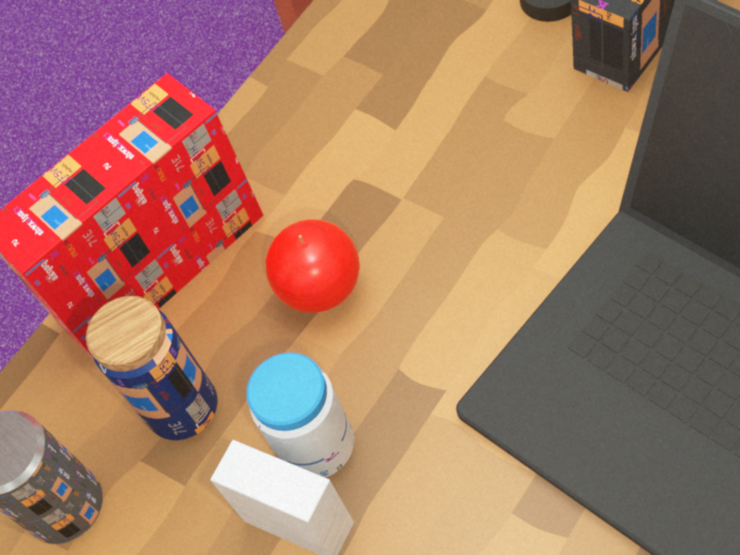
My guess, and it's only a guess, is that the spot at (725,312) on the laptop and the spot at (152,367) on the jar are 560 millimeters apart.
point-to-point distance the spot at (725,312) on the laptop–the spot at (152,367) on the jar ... 452 millimeters
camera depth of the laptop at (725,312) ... 915 millimeters
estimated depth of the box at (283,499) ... 814 millimeters
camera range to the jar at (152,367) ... 853 millimeters
